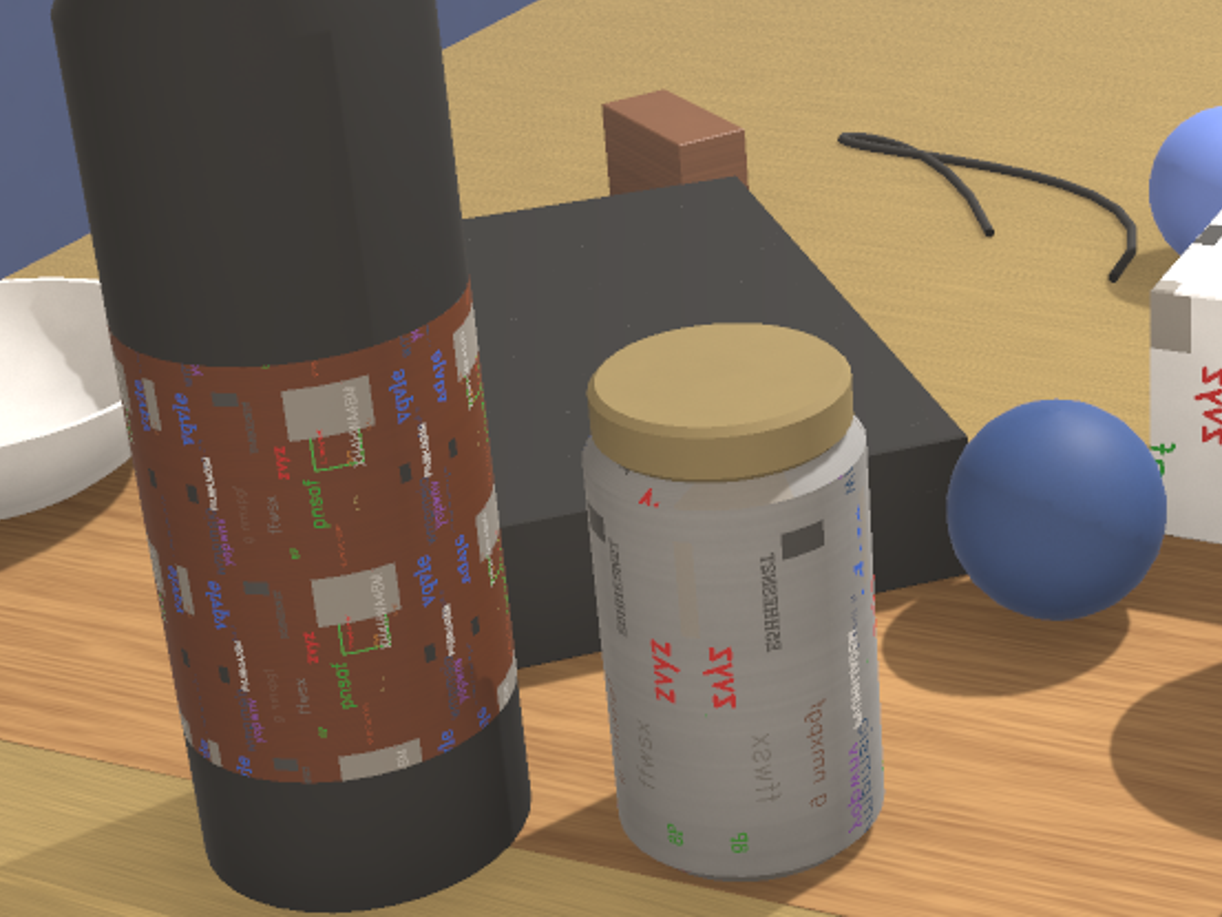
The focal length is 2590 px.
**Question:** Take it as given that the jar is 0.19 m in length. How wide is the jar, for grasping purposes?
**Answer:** 0.09 m

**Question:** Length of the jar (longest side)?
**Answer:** 0.19 m end to end.

